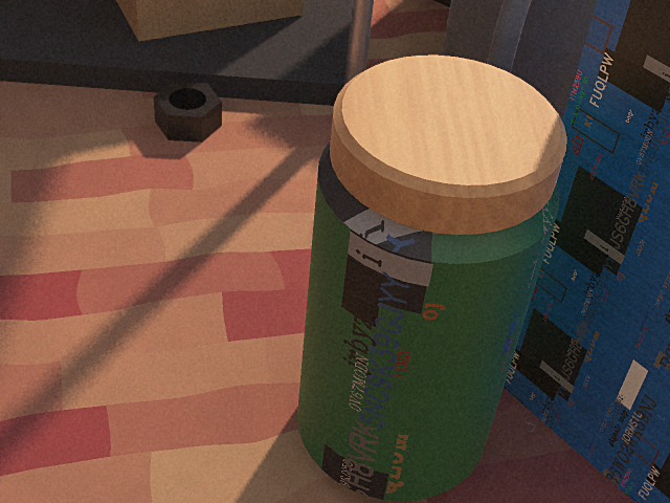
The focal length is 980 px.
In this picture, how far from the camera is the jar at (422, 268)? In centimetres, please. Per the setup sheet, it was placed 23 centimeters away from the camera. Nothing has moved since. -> 23 centimeters
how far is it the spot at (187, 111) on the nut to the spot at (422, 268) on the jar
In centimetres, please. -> around 21.7 centimeters
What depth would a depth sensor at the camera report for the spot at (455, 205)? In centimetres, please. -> around 21.9 centimeters
